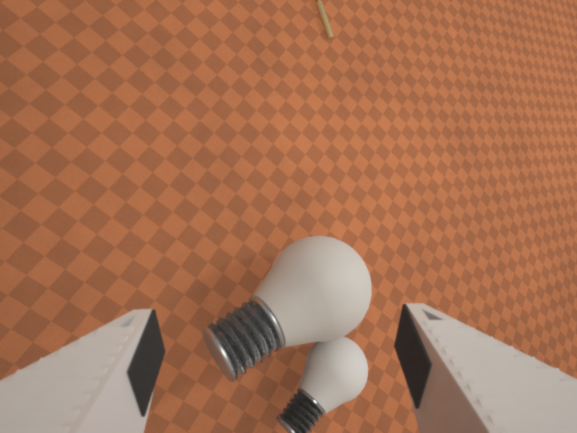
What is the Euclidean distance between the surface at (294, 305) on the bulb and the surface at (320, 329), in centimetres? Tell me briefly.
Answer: Estimated: 1.6 centimeters.
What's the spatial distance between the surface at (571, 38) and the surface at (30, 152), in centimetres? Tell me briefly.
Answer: Straight line: 50 centimeters.
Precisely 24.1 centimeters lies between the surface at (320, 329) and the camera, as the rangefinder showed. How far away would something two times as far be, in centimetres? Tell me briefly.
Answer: It works out to 48.2 centimeters.
